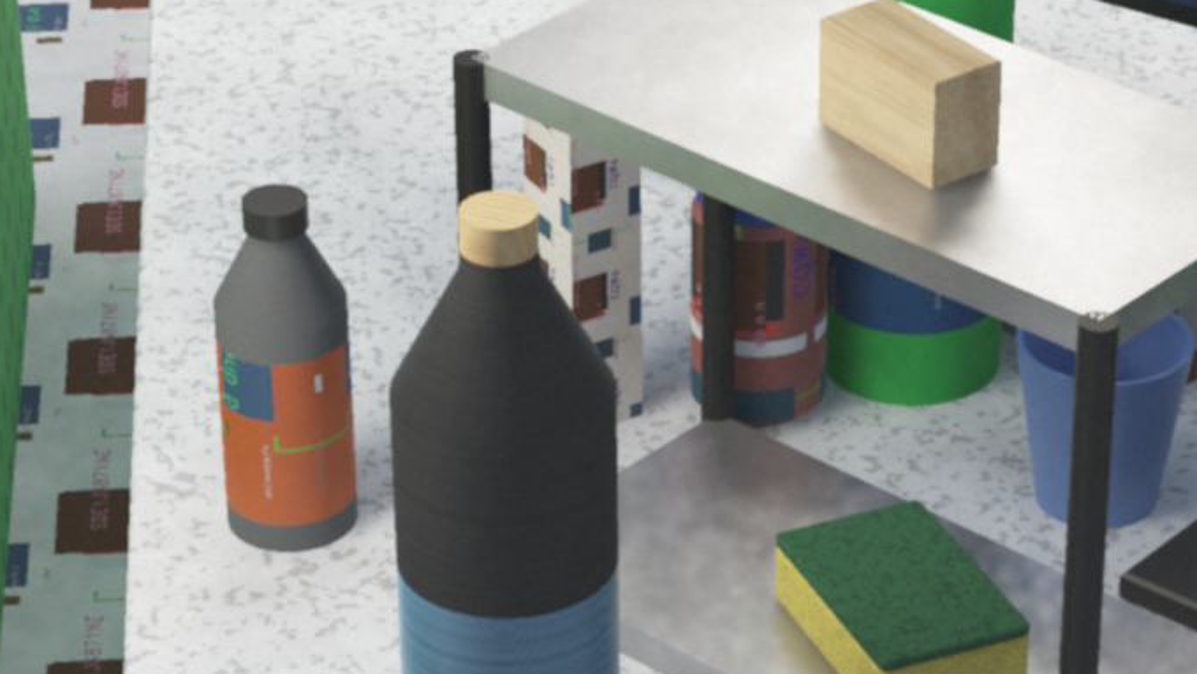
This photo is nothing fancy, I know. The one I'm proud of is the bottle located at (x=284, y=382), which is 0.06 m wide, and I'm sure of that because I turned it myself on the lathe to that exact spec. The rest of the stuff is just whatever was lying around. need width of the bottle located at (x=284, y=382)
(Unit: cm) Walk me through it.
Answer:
Actual size = 6.0 cm (as stated)
There's nothing to calculate: the width is 6.0 cm.
